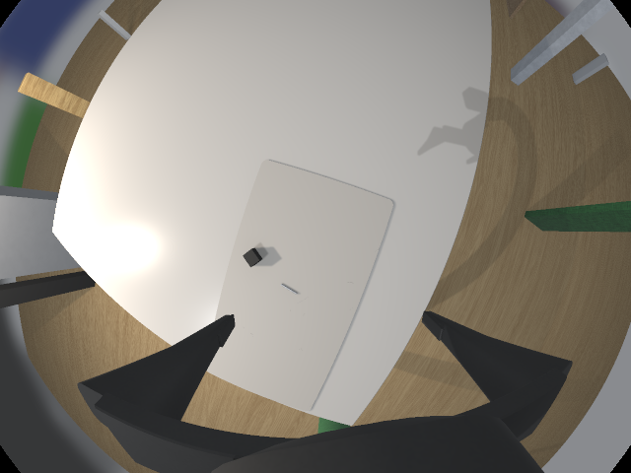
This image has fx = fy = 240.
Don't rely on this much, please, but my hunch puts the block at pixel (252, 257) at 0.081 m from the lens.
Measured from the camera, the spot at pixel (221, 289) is 0.395 m away.
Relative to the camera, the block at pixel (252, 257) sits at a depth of 0.367 m.
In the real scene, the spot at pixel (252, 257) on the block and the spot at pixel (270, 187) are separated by 0.119 m, point to point.
